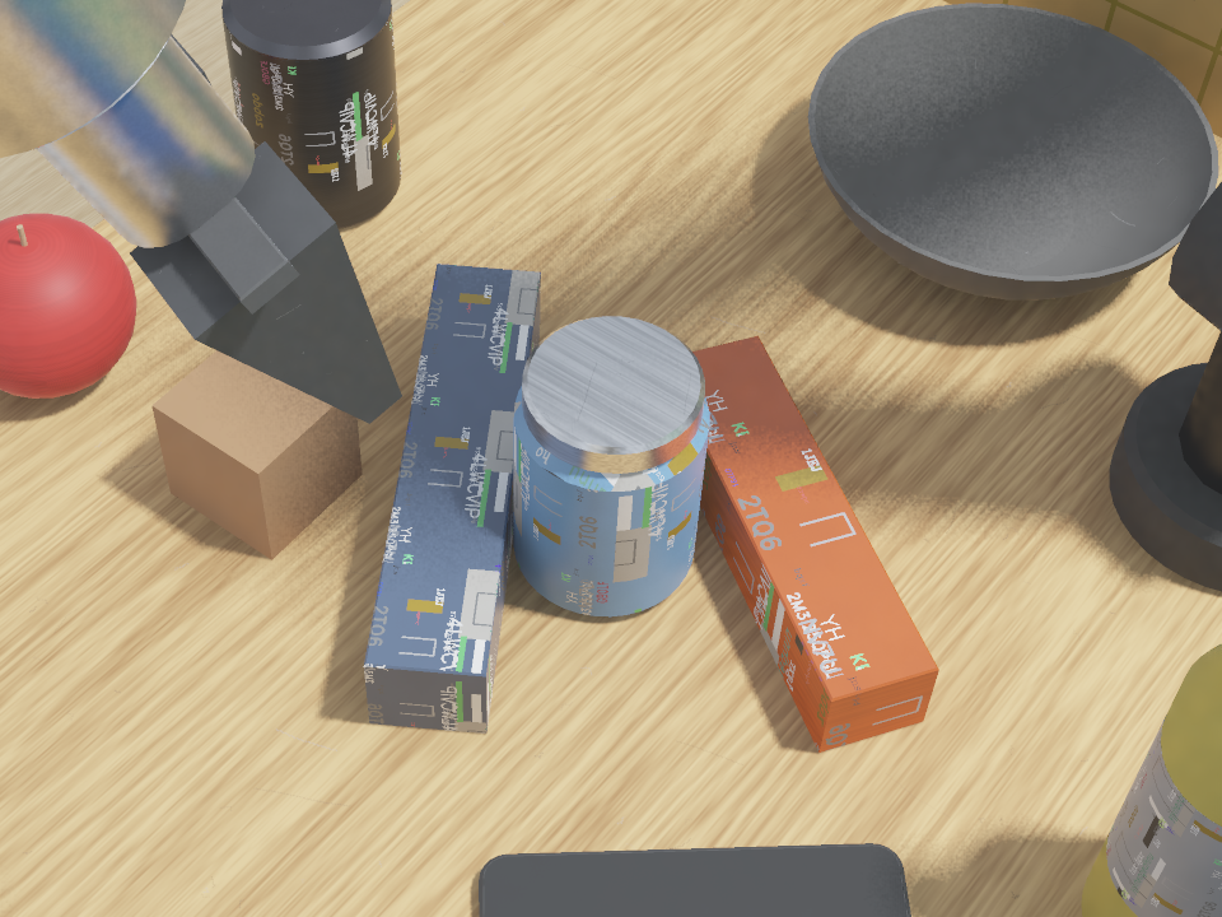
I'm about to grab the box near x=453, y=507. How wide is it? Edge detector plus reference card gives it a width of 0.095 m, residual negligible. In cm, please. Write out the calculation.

Physical size = 9.5 cm, as given
No estimate is needed, so the answer is 9.5 cm.
